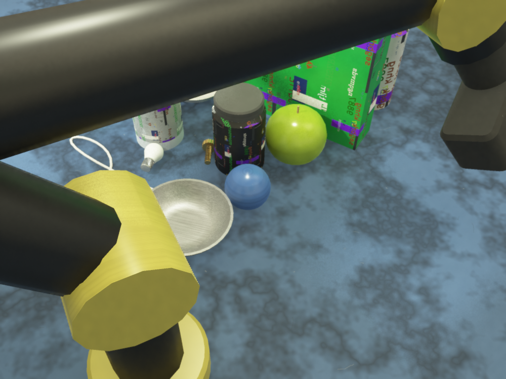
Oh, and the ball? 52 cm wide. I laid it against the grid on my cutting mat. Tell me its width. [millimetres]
I think there's been a mix-up: it looks like 52 millimetres, not 52 cm.
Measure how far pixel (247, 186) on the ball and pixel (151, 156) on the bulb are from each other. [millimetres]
approximately 146 millimetres
